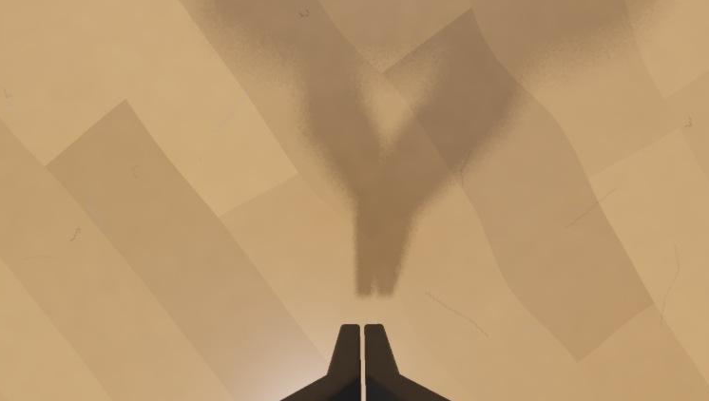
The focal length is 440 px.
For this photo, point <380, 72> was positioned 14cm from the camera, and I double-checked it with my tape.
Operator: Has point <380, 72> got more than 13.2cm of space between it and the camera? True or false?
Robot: True.
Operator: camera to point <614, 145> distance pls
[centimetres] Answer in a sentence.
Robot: The depth is 14.3cm.
